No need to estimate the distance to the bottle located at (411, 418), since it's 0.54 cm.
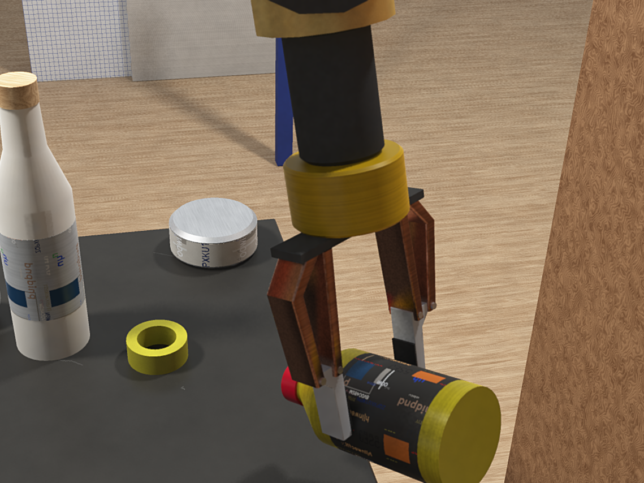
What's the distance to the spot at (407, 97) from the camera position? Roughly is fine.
3.27 m

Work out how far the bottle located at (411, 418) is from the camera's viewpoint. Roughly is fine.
I think there's been a mix-up: it looks like 0.54 m, not 0.54 cm.

